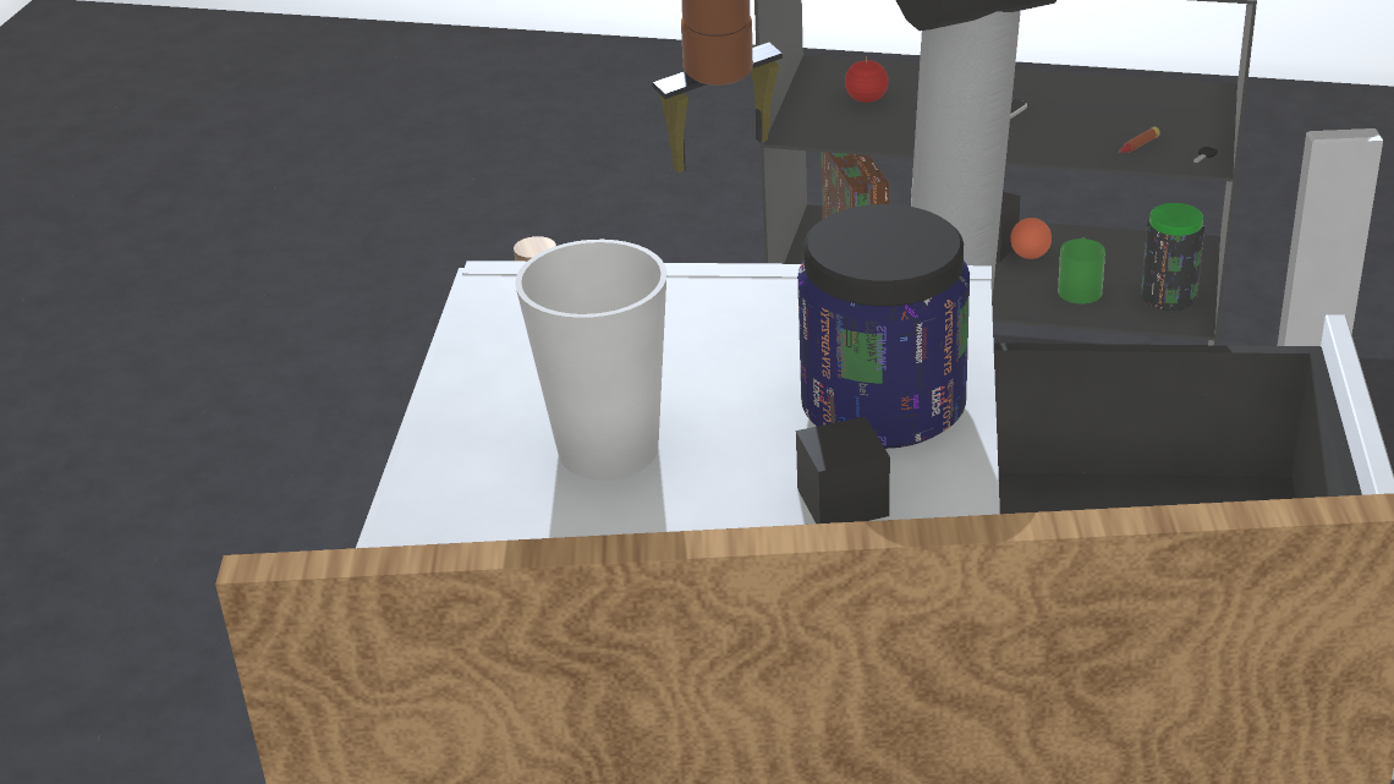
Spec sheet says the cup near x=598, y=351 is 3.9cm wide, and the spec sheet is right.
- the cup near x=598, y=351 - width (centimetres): 3.9
